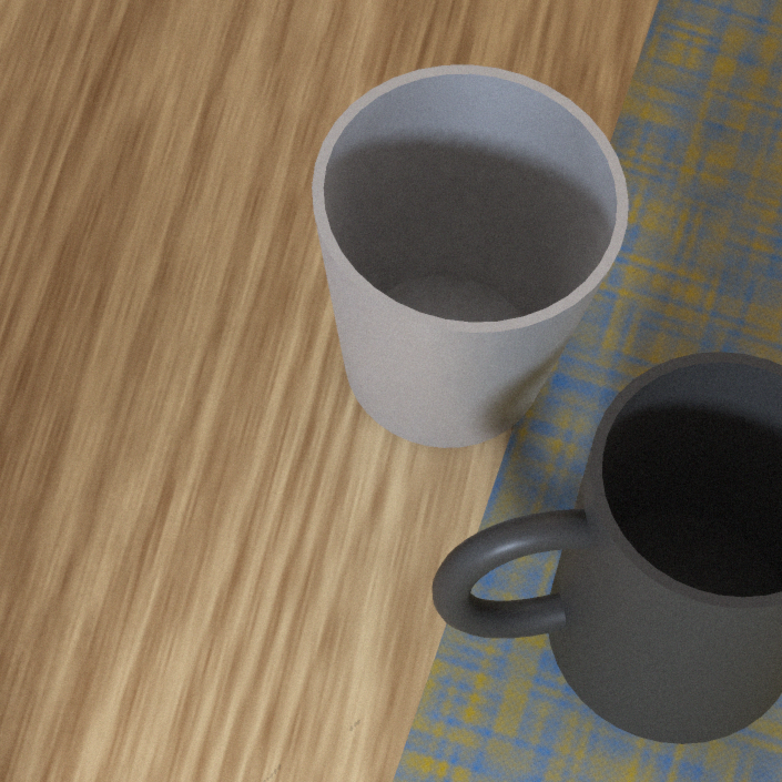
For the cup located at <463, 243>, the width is 0.079 m.
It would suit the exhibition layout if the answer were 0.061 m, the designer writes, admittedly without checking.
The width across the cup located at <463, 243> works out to 0.079 m.
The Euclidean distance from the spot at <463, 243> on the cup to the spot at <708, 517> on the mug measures 0.106 m.
